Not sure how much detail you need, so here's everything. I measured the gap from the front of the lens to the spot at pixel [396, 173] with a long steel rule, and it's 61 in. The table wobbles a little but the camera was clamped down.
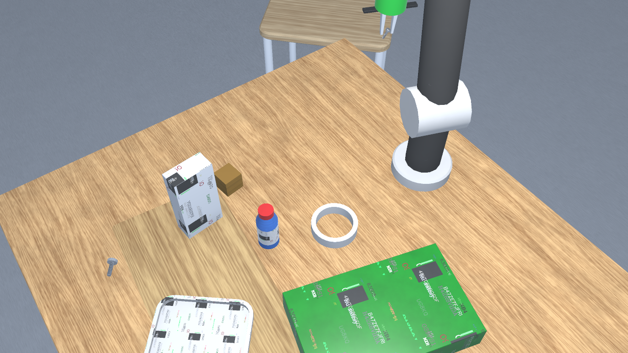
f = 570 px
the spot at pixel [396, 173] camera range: 61 in
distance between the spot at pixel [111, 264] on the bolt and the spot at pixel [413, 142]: 31.9 in
